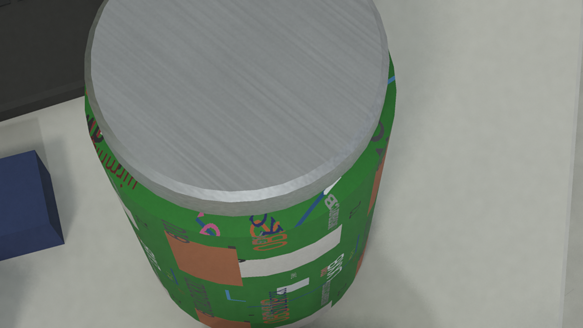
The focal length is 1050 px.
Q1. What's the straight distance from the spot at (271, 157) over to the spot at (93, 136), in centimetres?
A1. 5.3

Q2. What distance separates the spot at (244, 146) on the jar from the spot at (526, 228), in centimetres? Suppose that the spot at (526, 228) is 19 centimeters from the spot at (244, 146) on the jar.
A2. 19

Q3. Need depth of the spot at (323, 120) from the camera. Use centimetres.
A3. 26.8

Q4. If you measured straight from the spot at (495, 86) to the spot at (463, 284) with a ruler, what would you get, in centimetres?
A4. 8.7

